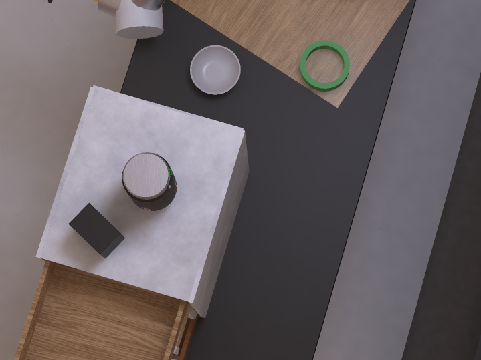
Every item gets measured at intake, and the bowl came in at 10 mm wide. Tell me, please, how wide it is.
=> It looks closer to 10 centimeters, so I'd double-check that 10 mm.
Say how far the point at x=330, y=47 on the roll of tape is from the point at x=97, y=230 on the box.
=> That's roughly 74 centimeters.
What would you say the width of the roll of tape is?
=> It measures about 10 centimeters.
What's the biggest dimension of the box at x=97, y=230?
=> 8 centimeters or so.
